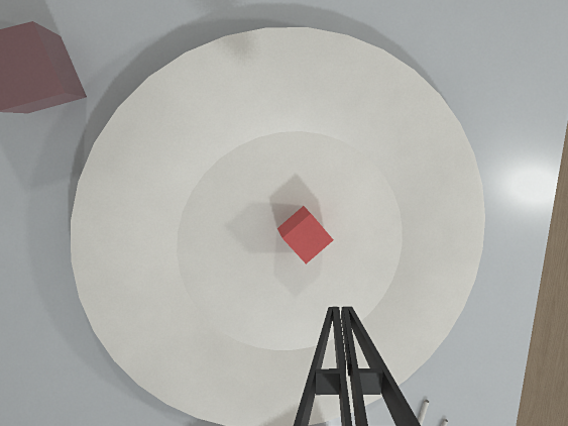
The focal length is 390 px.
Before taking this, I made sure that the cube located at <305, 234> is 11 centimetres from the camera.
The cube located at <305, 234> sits 11 centimetres from the camera.
